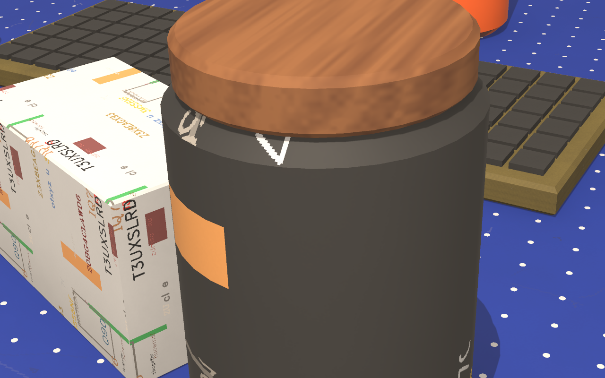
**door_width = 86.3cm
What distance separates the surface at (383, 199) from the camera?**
22.7cm

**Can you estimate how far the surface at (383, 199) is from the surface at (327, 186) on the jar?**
1.4cm

